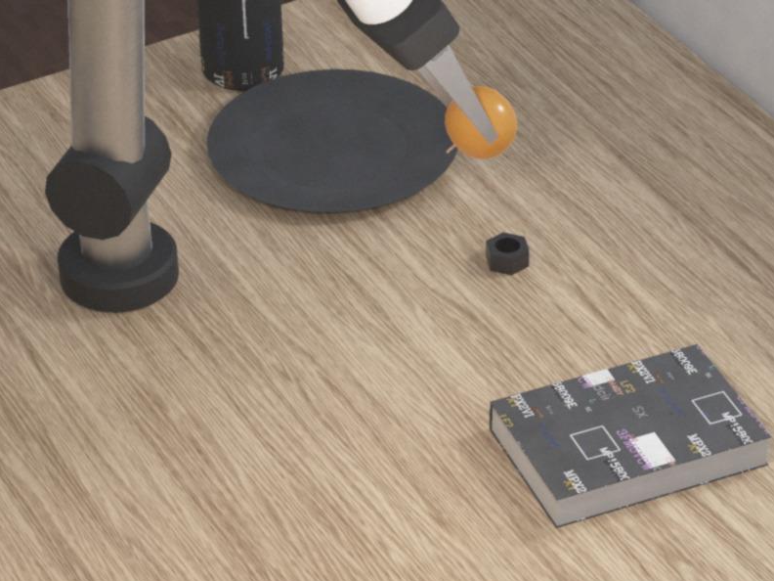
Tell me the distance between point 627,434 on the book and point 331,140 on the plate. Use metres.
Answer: around 0.57 m
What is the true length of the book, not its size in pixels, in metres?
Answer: around 0.21 m
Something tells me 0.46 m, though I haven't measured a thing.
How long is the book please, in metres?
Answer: around 0.21 m
